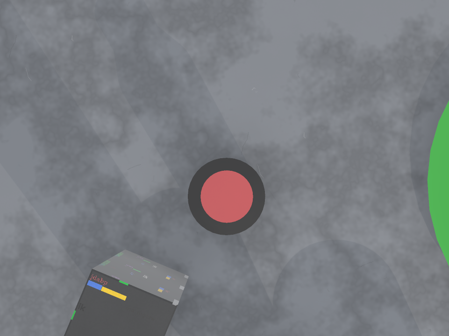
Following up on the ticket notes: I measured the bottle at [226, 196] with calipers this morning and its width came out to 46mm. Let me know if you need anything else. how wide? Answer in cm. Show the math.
True size ≈ 4.6 cm (from the question)
There's nothing to calculate: the width is 4.6 cm.
